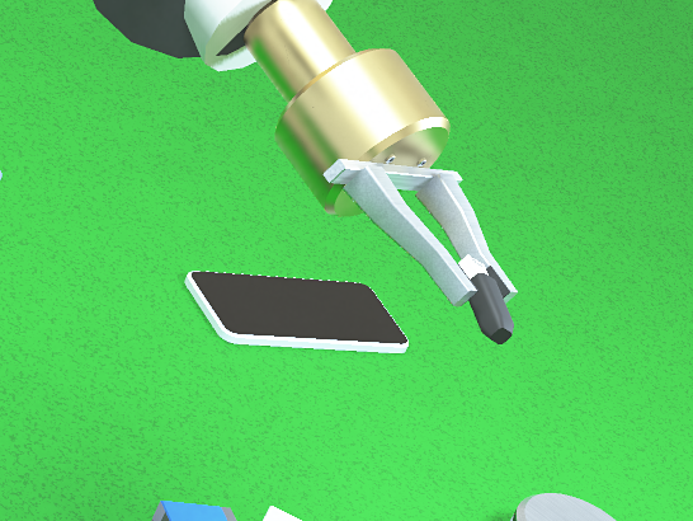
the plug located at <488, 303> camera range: 1.5 meters
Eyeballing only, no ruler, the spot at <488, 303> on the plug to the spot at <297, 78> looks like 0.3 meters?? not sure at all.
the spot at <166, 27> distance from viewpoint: 1.56 meters
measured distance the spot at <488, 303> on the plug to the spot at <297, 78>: 0.14 meters
